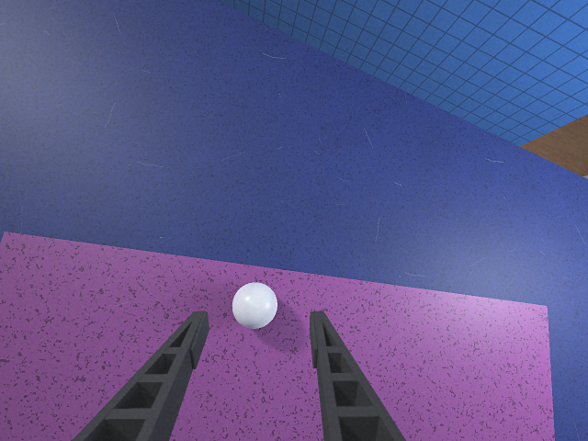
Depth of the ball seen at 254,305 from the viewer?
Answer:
10.6 in, roughly.
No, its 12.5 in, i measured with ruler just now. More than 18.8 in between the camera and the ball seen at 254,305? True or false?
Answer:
False
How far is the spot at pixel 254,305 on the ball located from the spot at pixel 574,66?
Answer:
28.5 in
